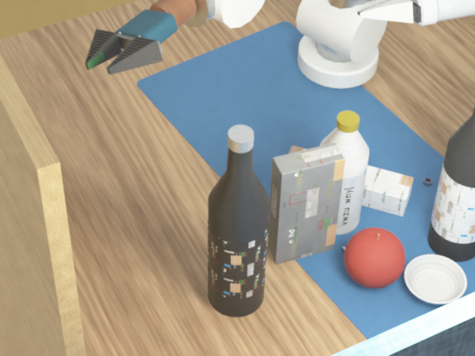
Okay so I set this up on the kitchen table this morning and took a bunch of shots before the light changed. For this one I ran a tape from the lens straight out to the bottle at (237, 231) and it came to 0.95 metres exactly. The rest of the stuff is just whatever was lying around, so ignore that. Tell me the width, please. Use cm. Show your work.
Distance ≈ 95.0 cm (given)
Edge pixels: (208, 221), (268, 221)
Apparent size = 268 - 208 = 60 px
Focal length ≈ 1040 px
Actual size = distance · apparent size / focal length = 95.0 · 60 / 1040 = 5.5 cm
